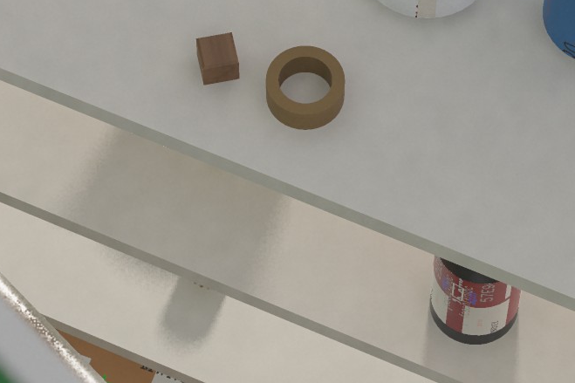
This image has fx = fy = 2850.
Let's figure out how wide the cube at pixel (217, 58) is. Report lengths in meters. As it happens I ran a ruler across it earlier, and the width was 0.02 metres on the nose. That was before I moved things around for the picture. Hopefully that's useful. 0.02 metres
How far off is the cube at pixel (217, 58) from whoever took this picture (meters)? about 1.48 metres
